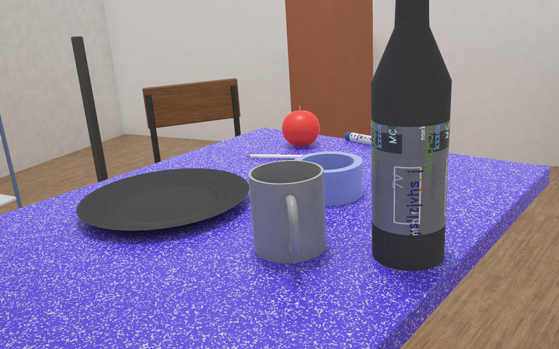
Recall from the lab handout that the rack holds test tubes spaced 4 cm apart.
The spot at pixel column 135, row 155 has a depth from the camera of 439.3 cm.
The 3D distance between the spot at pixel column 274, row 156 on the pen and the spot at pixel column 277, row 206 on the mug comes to 39.1 cm.
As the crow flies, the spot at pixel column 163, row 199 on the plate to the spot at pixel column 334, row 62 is 220 cm.
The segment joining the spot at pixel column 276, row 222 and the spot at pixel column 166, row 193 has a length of 29 cm.
